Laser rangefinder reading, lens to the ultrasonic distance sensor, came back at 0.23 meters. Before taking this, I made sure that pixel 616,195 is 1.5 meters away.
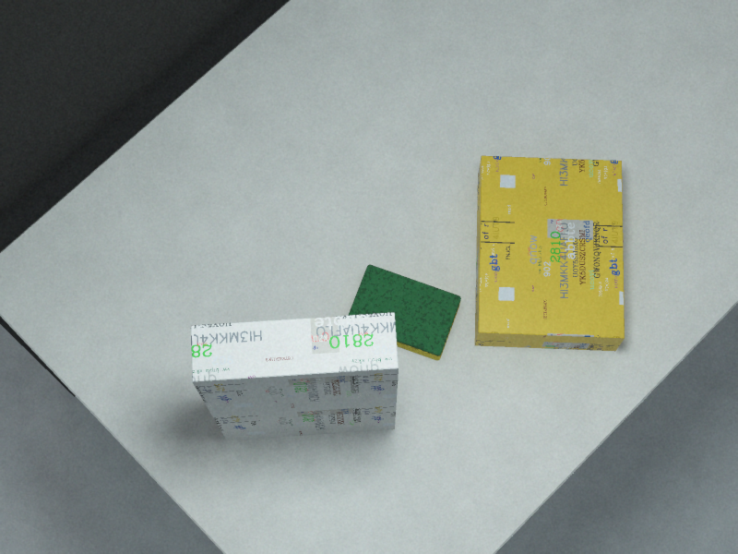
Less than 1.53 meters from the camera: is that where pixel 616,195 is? yes
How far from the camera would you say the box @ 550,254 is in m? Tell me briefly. 1.48 meters from the camera.
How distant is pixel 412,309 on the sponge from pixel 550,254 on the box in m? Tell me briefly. It comes to 0.16 meters.
